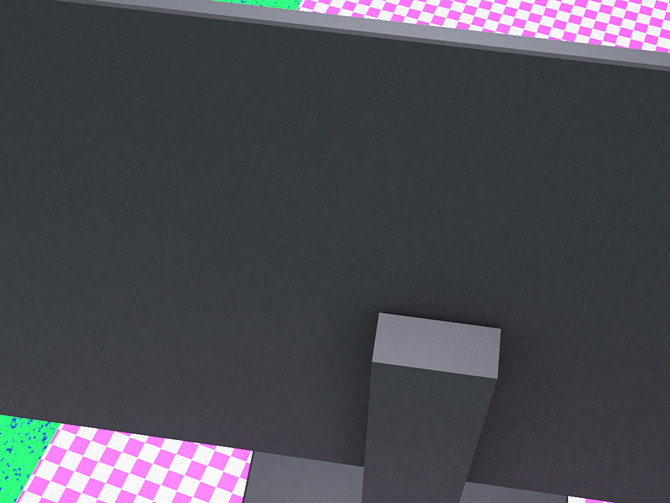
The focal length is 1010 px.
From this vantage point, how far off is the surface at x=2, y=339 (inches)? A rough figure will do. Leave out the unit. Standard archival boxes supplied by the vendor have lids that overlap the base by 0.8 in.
21

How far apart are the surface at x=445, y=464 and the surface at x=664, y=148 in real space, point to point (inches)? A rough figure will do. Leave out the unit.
10

